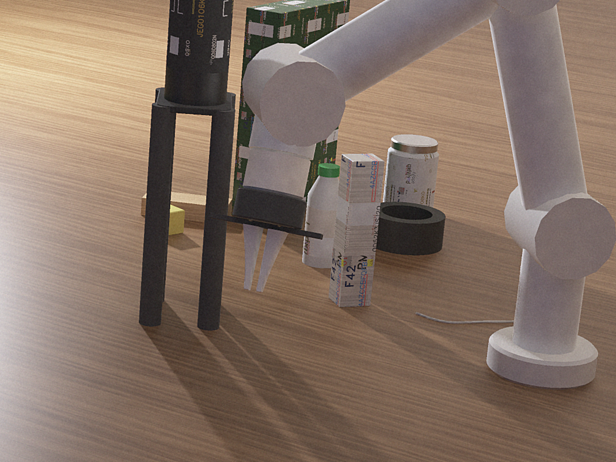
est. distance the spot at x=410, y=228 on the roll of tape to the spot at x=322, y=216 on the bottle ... 0.17 metres
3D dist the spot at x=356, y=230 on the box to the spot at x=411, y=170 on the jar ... 0.45 metres
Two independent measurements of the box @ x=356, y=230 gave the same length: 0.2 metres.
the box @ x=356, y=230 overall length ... 0.2 metres
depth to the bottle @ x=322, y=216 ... 2.34 metres
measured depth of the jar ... 2.6 metres
